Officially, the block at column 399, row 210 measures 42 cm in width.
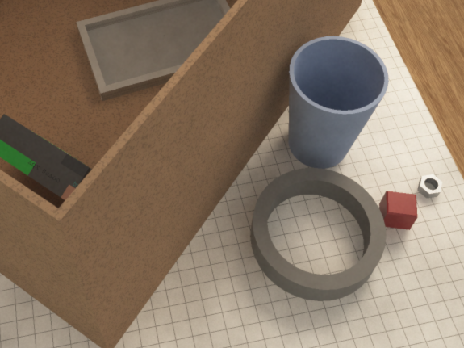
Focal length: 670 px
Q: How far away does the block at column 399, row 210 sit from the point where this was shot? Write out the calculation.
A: 42 cm can't be right, so I'll go by the picture.
Actual span ~ 2.7 cm
Endpoints: (379, 208), (416, 212)
Span in pixels = sqrt((416 - 379)**2 + (212 - 208)**2) = 37 px
Depth = focal length * actual span / span in pixels = 670 * 2.7 / 37 = 48.9 cm
